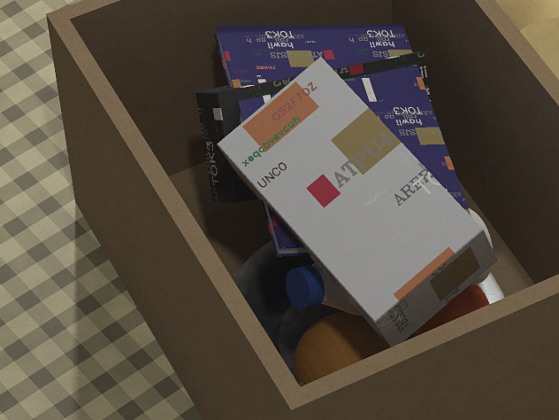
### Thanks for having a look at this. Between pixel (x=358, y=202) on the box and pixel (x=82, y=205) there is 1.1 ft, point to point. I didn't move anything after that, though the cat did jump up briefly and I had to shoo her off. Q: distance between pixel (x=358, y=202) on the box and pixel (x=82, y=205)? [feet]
1.1 ft

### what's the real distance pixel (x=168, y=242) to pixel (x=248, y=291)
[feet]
about 0.6 ft

